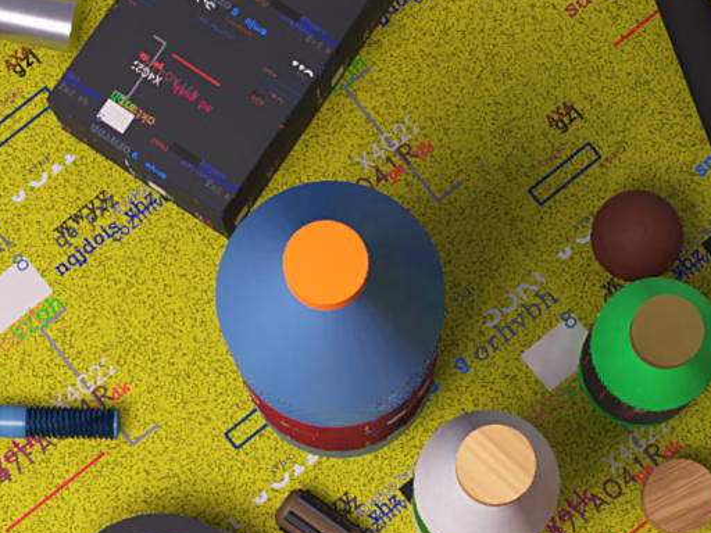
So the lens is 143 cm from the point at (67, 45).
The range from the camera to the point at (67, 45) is 143 cm.
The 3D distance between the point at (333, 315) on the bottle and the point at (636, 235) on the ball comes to 31 cm.
